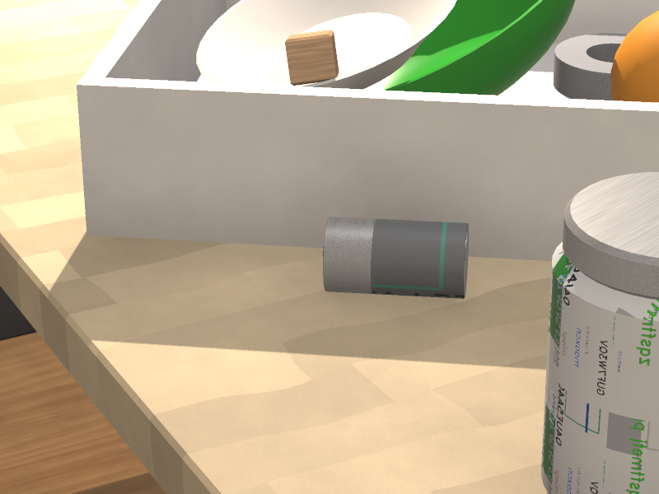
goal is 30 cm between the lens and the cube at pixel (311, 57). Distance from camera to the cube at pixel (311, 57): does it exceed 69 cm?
yes
